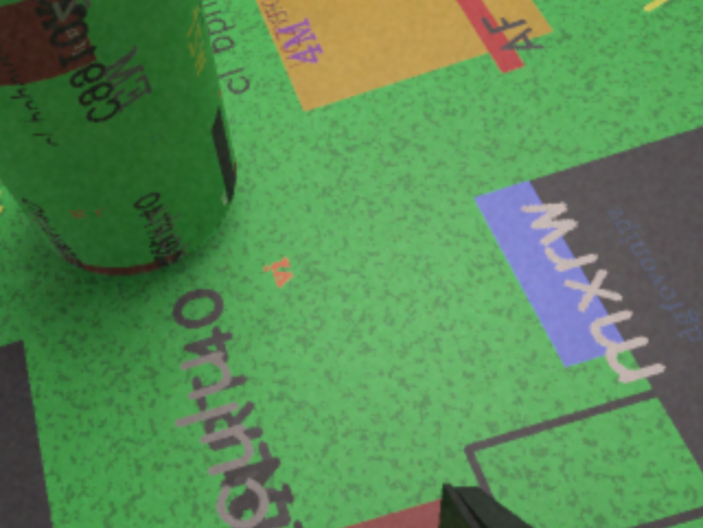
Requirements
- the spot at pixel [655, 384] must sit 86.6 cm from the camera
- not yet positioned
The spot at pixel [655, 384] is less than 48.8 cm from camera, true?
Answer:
yes
